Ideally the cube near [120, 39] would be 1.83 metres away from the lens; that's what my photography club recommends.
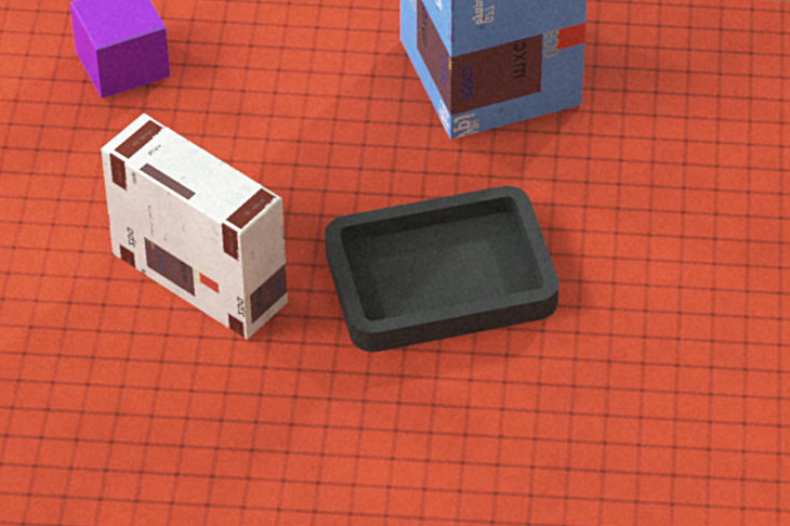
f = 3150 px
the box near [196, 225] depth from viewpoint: 1.43 metres.
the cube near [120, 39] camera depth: 1.55 metres.
